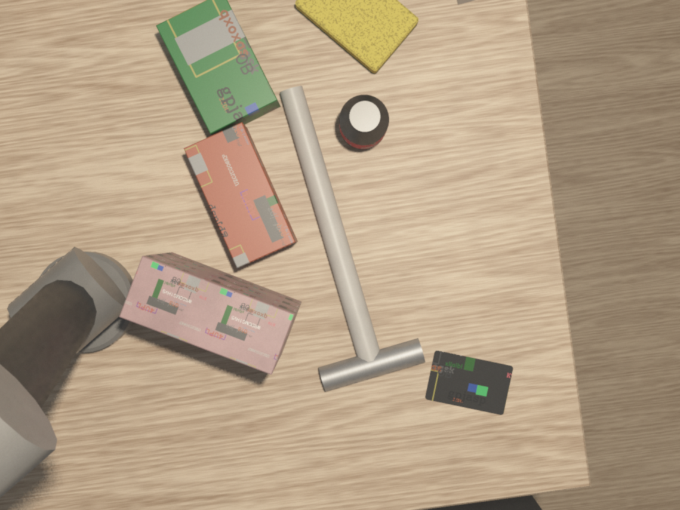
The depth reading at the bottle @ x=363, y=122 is 4.1 feet.
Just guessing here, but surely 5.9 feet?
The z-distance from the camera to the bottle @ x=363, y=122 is 4.1 feet.
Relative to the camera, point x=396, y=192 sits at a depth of 4.5 feet.
